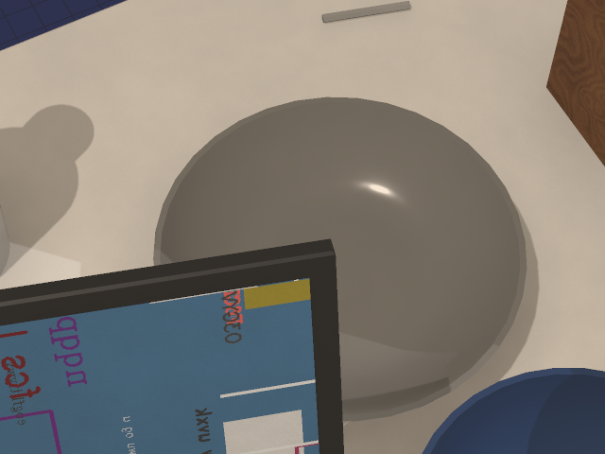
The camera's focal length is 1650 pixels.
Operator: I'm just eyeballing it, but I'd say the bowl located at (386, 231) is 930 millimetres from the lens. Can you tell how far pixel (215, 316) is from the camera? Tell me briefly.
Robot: Pixel (215, 316) sits 534 millimetres from the camera.
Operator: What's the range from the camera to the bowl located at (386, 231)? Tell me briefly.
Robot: The camera is separated from the bowl located at (386, 231) by 778 millimetres.
